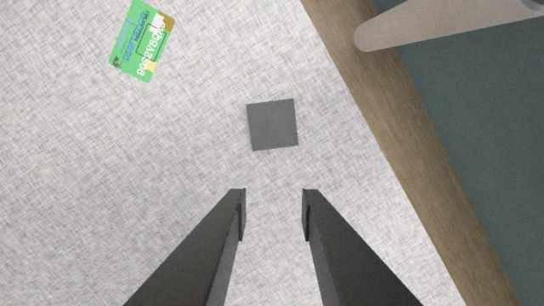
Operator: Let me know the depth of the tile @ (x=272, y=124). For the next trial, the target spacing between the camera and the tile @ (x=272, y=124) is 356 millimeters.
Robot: Approximately 410 millimeters
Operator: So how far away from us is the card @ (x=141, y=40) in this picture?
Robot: Approximately 389 millimeters
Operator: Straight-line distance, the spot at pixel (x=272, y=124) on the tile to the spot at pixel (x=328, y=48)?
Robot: Approximately 692 millimeters
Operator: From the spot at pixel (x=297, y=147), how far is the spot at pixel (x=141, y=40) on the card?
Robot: Approximately 237 millimeters
